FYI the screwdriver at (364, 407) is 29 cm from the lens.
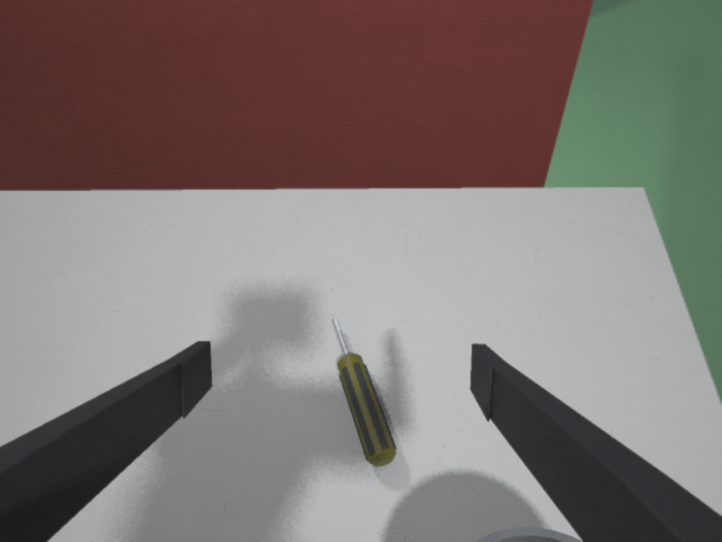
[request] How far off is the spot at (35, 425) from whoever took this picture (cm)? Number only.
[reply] 32.6
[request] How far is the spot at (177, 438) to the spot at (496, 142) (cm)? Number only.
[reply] 63.5
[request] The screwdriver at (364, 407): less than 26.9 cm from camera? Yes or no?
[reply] No.
